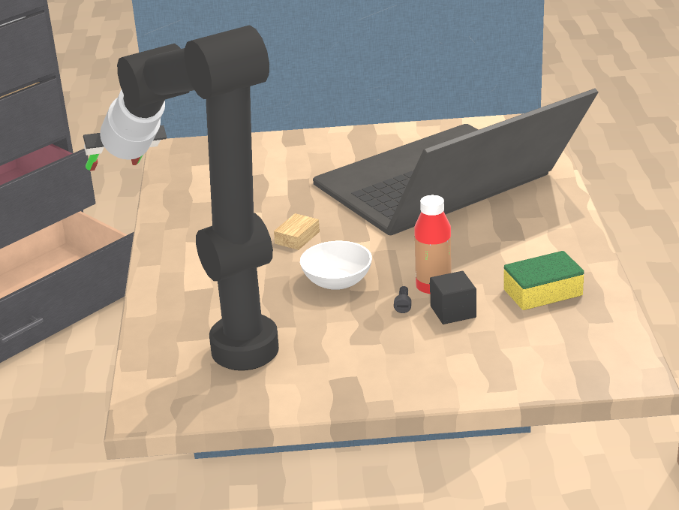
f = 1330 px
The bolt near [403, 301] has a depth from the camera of 5.6 feet.
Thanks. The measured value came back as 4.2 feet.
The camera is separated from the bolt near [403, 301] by 4.2 feet.
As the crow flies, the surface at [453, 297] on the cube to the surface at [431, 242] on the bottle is 0.2 feet.
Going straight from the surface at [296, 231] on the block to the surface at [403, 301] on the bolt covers 0.6 feet.
